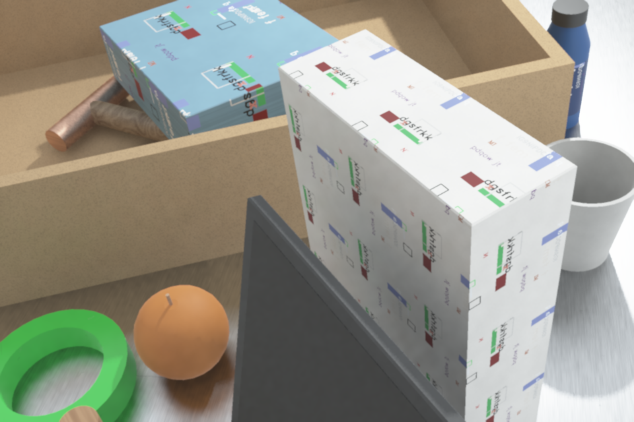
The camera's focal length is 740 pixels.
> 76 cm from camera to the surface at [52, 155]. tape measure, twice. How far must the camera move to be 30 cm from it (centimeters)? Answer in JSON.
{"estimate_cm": 46}
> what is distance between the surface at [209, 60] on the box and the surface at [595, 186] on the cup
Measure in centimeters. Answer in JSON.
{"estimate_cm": 36}
